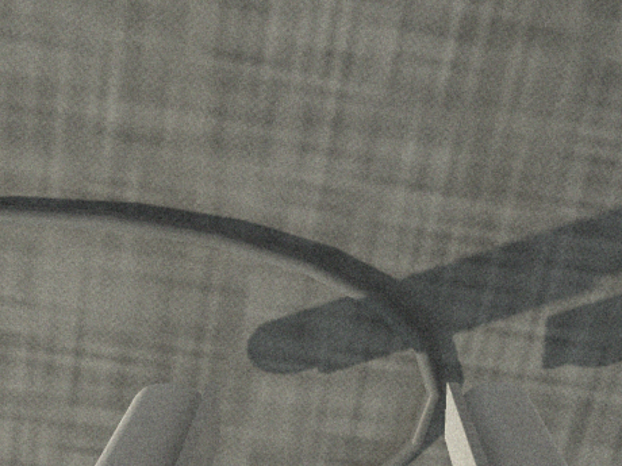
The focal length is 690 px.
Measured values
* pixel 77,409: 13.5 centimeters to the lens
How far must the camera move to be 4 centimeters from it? 9.5 centimeters
